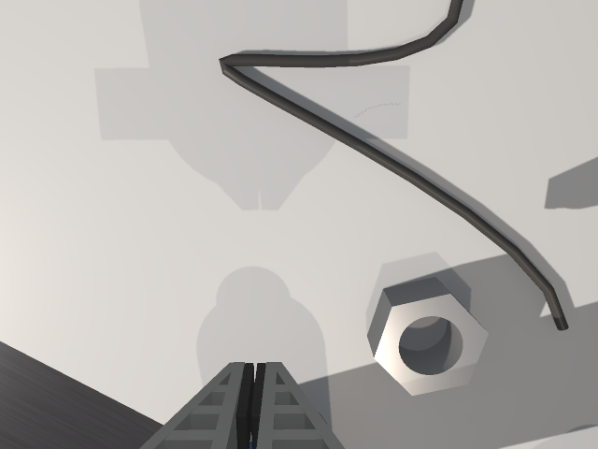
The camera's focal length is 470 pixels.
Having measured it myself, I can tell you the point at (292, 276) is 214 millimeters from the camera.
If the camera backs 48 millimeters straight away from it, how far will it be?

Going by the figure you gave, it's 262 millimeters.

